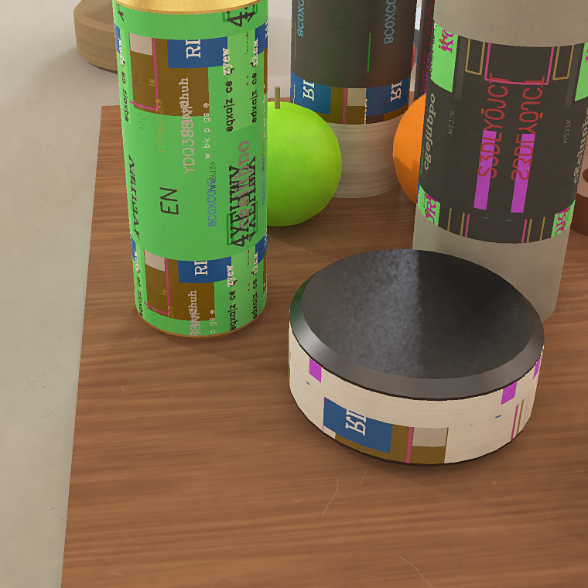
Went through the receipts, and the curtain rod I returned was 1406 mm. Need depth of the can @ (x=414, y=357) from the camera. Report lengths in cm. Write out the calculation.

Physical size ≈ 8.0 cm
Endpoints: (289, 336), (537, 378)
Size in pixels = √((537 - 289)² + (378 - 336)²) = 252 px
Focal length ≈ 890 px
Distance = focal length × physical size / size in pixels = 890 × 8.0 / 252 = 28.3 cm
